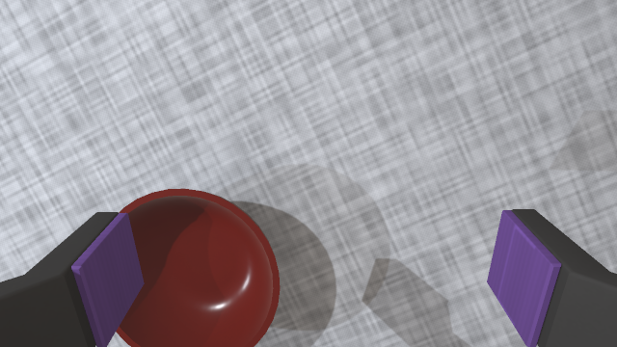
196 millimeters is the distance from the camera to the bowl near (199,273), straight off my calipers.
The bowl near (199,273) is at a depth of 196 millimeters.
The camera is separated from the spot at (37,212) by 202 millimeters.
